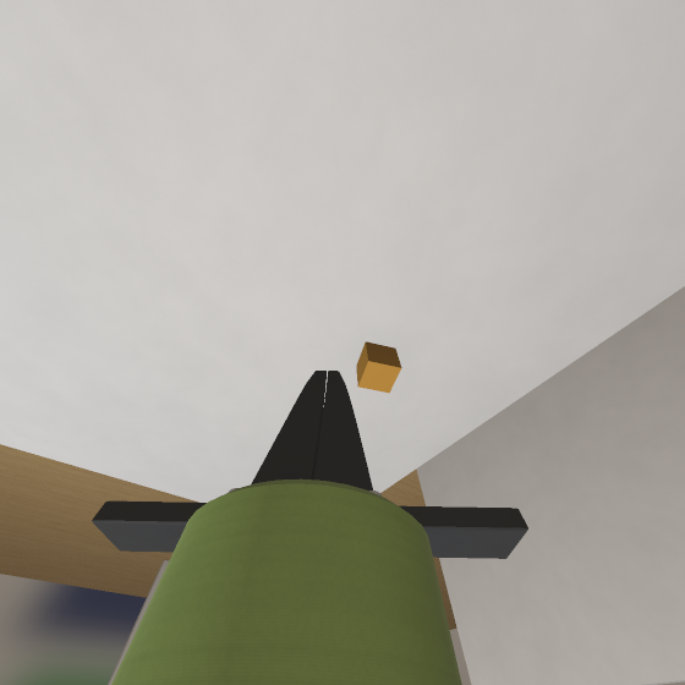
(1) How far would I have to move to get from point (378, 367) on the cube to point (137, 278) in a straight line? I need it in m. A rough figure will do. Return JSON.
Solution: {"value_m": 0.21}
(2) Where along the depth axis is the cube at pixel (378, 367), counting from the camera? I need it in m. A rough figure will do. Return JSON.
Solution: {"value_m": 0.23}
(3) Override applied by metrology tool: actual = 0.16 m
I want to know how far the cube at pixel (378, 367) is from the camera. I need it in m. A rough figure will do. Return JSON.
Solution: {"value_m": 0.16}
